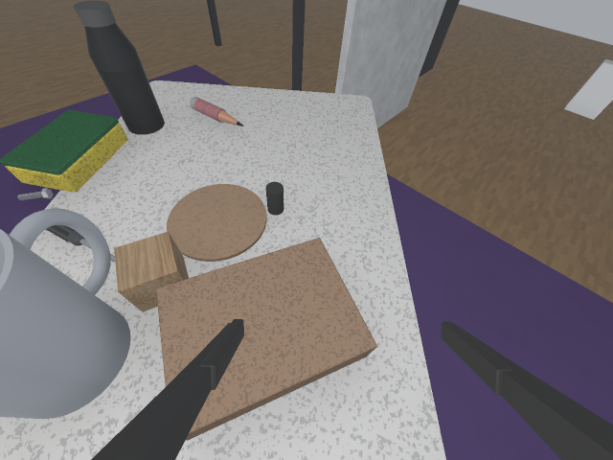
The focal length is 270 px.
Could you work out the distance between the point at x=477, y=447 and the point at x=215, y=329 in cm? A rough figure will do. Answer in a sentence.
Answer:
The point at x=477, y=447 and the point at x=215, y=329 are 18 cm apart.
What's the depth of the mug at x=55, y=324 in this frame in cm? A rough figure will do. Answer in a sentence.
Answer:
The range from the camera to the mug at x=55, y=324 is 13 cm.
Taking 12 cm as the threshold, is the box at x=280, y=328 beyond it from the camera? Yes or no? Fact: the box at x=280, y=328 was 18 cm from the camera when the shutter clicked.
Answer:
yes
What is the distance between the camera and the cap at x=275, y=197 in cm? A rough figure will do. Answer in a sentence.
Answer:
The cap at x=275, y=197 has a depth from the camera of 26 cm.
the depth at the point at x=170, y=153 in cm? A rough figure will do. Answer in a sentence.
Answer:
The point at x=170, y=153 has a depth from the camera of 33 cm.
